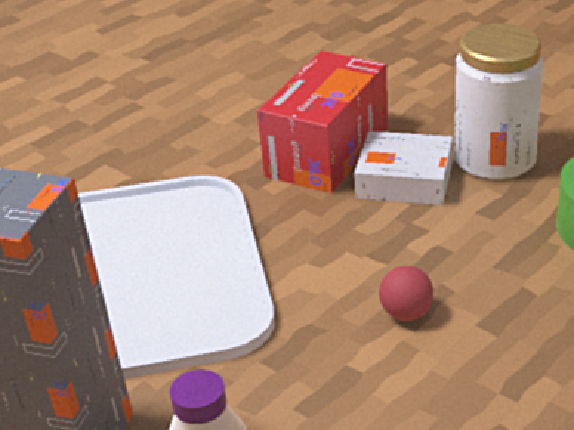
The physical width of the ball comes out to 1.6 in.
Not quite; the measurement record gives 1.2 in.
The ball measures 1.2 in across.
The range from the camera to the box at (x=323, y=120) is 27.8 in.
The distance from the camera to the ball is 24.2 in.
